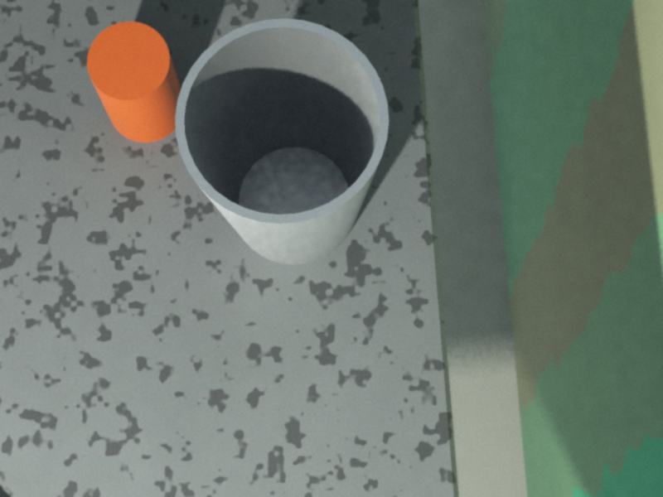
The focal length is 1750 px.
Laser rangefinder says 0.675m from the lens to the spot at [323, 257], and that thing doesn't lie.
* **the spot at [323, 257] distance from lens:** 0.675m
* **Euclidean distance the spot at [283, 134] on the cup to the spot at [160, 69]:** 0.059m
